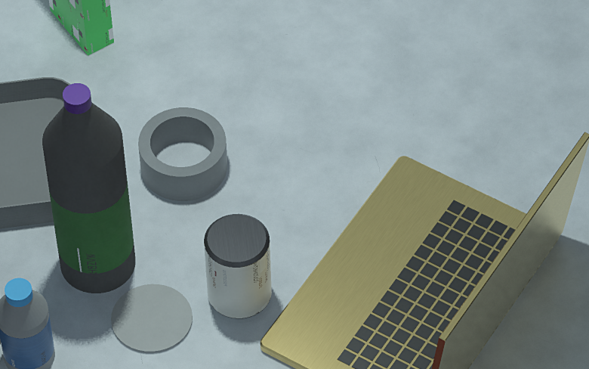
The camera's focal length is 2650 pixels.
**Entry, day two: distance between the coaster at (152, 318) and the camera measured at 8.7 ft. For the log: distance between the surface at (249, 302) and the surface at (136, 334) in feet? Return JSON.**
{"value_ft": 0.4}

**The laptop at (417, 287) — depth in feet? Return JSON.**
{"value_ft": 8.7}

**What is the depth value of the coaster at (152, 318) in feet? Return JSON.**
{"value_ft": 8.7}

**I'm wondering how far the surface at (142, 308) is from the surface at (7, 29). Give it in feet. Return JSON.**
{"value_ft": 1.3}

